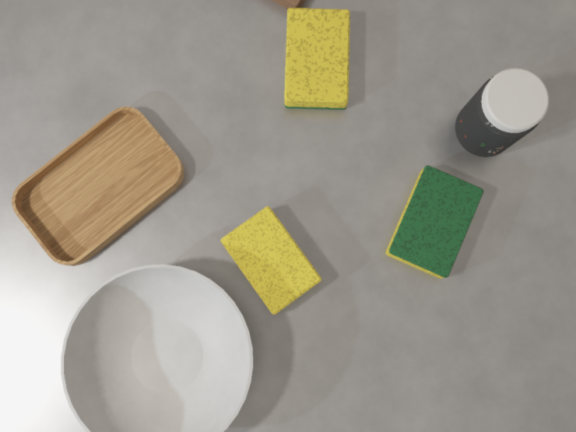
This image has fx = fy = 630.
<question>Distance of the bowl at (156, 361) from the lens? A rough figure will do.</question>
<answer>26 inches.</answer>
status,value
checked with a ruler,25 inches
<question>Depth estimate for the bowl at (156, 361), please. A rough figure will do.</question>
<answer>25 inches.</answer>
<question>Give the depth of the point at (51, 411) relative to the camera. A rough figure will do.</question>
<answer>25 inches.</answer>
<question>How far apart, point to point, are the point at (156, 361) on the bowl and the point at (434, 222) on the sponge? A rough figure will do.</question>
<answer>12 inches.</answer>
